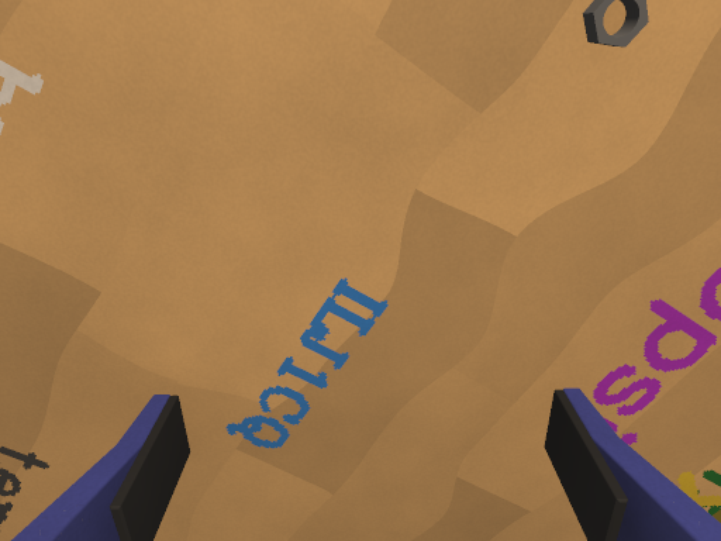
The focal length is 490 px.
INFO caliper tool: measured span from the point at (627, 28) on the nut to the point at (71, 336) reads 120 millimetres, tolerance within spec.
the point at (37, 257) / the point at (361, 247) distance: 64 millimetres
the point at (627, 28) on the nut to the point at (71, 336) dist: 120 millimetres
